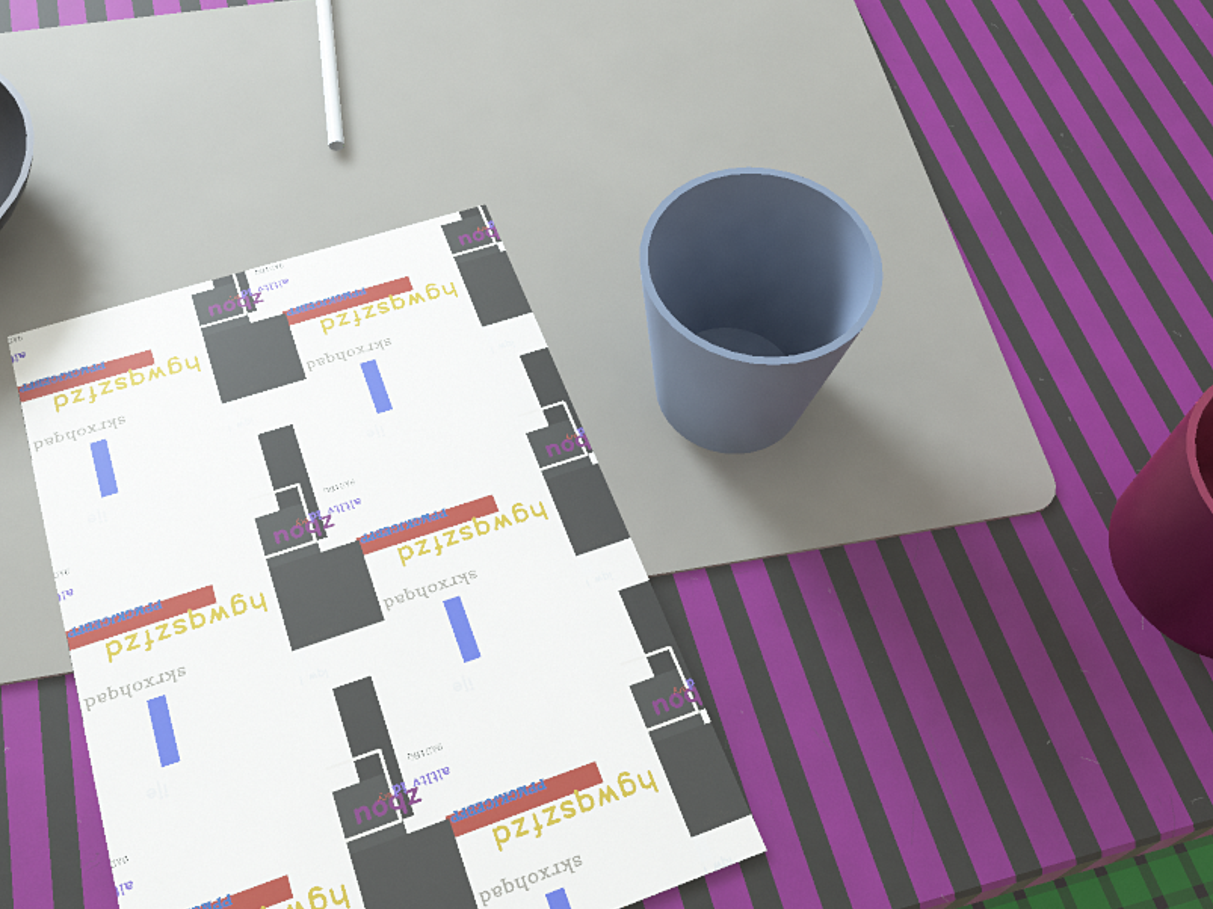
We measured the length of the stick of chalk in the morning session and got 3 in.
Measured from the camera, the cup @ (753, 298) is 22 in away.
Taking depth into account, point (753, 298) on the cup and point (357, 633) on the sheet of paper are 8 in apart.
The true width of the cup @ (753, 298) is 3 in.
